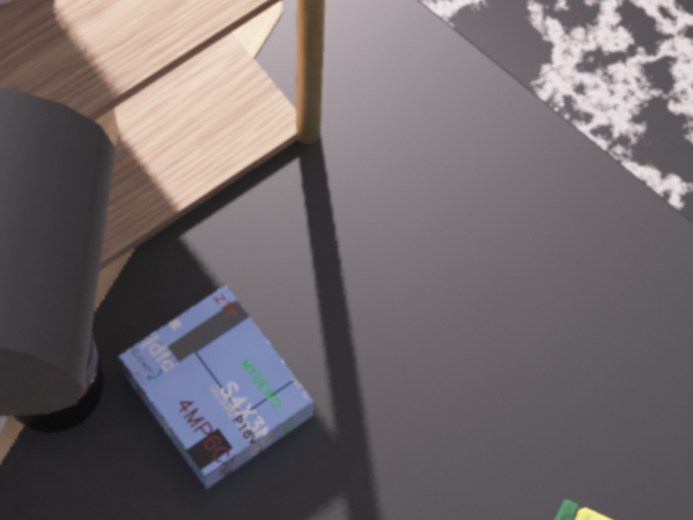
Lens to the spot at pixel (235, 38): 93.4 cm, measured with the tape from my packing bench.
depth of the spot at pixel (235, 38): 93.4 cm
